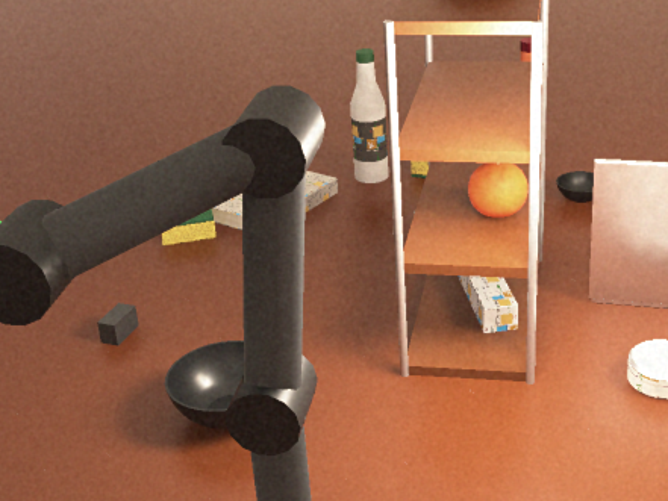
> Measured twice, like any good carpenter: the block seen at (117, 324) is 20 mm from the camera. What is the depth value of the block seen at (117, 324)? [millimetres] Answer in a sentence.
About 1437 mm, going by the photo. Is 20 mm a typo?
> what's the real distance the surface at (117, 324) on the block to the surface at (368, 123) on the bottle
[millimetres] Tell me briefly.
Looks like 596 mm.
